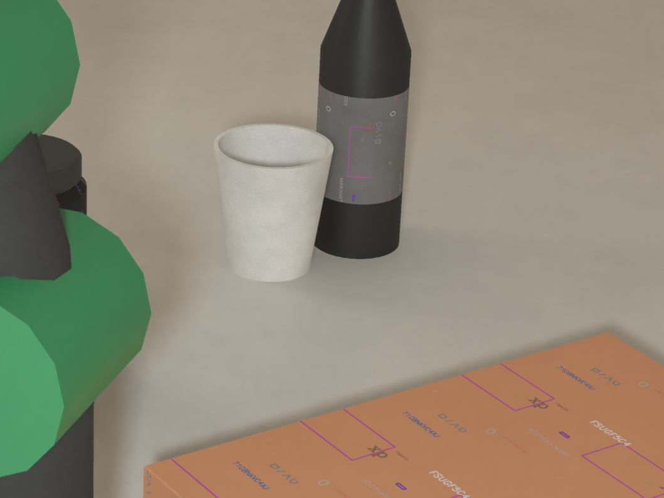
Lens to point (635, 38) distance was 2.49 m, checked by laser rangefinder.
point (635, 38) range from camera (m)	2.49
